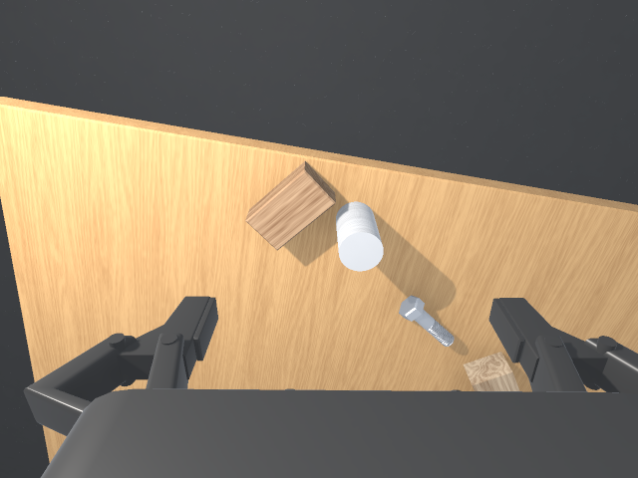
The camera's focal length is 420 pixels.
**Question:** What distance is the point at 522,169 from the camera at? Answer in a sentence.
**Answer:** I'd estimate 1162mm.

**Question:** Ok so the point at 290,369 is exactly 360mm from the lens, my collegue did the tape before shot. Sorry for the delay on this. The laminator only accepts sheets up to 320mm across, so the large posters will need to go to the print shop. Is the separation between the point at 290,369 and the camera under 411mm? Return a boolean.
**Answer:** True

